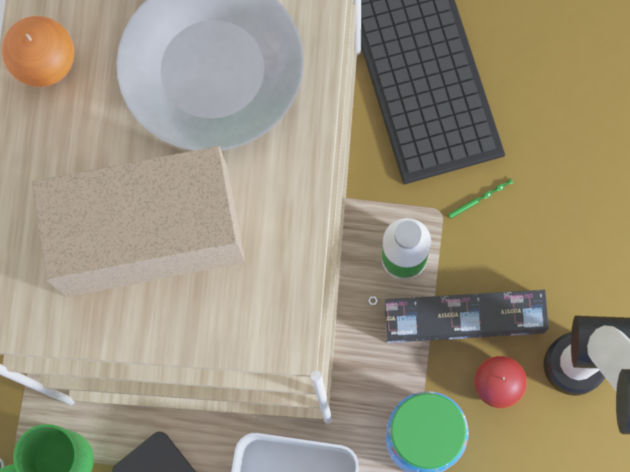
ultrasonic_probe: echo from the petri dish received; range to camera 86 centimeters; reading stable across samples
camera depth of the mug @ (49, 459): 153.2 centimeters
